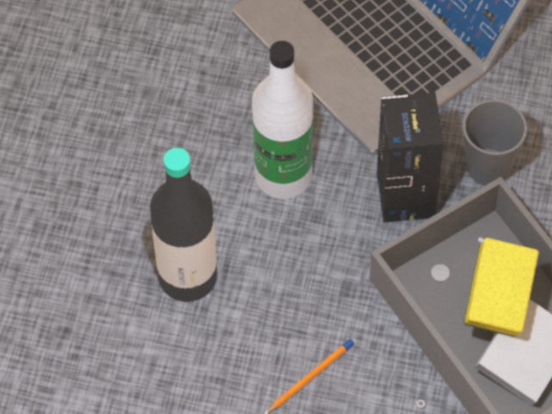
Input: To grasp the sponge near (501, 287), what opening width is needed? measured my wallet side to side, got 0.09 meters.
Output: The width of the sponge near (501, 287) is 0.07 meters.
